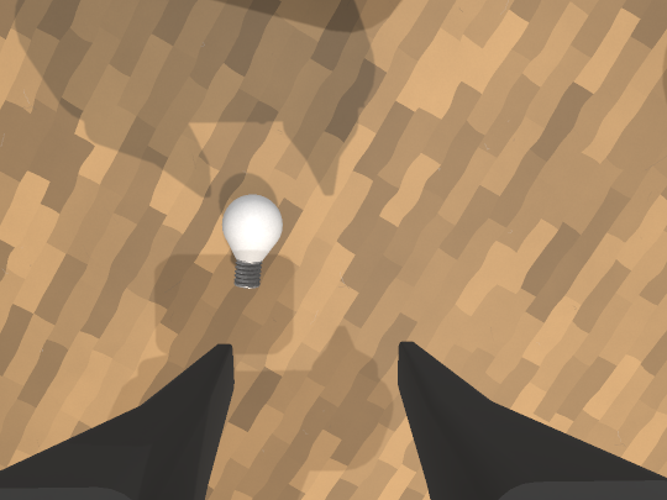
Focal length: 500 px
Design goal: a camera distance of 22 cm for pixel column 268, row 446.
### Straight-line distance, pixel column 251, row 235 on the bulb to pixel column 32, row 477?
~13.8 cm

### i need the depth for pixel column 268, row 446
~25.1 cm

